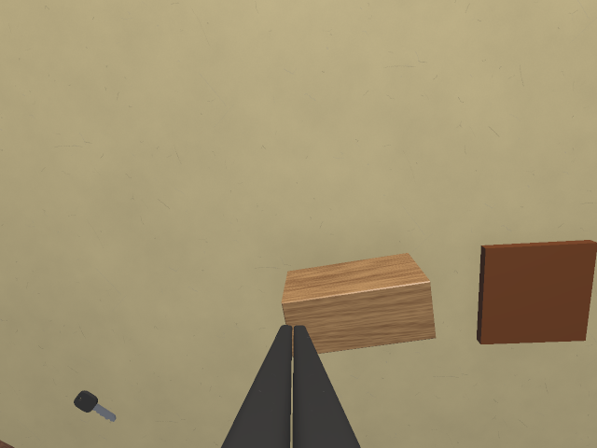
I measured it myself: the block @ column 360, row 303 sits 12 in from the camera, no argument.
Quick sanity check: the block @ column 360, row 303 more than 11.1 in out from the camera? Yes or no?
yes
